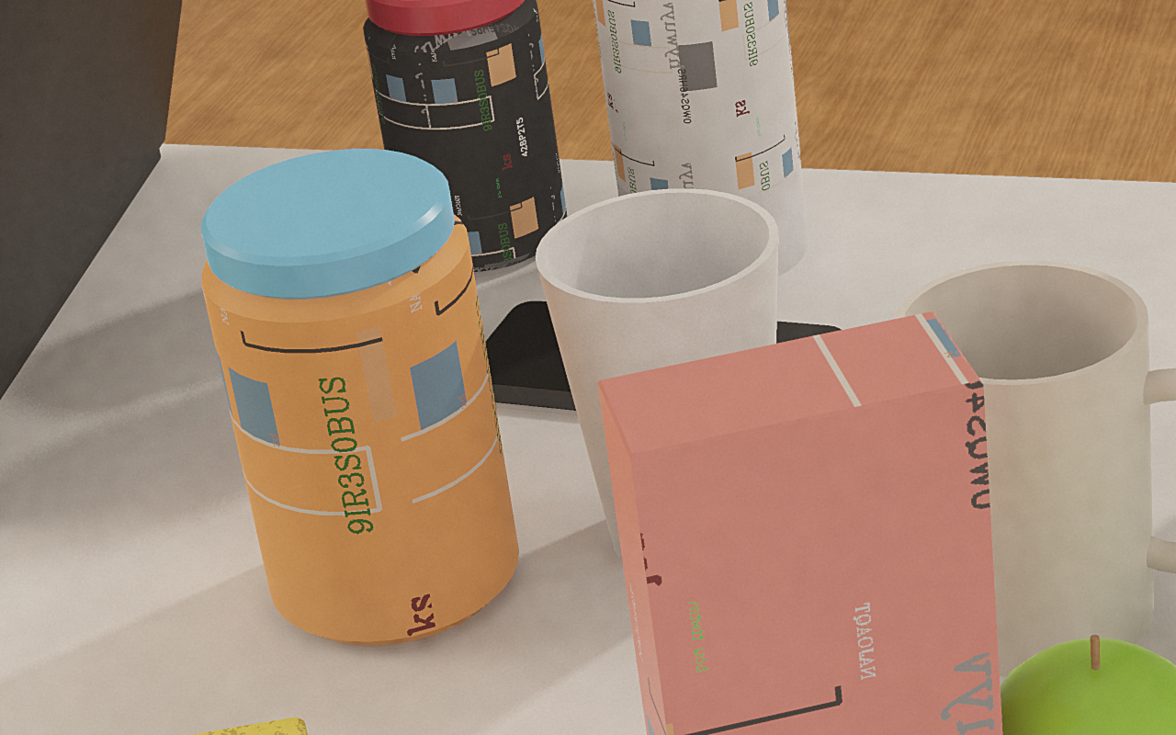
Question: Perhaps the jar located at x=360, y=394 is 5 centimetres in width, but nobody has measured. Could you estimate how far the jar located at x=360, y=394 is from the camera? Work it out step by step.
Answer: Real size ~ 8.5 cm
Opposite edges: (231, 419), (489, 376)
Apparent size = sqrt((489 - 231)**2 + (419 - 376)**2) = 262 px
Focal length ~ 2610 px
Depth = focal length * real size / apparent size = 2610 * 8.5 / 262 = 84.7 cm
